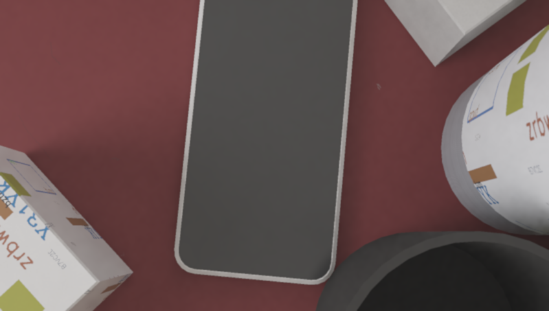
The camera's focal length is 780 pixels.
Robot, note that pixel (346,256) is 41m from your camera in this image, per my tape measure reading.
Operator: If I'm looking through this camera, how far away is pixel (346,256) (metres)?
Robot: I think there's been a mix-up: it looks like 0.347m, not 41m.
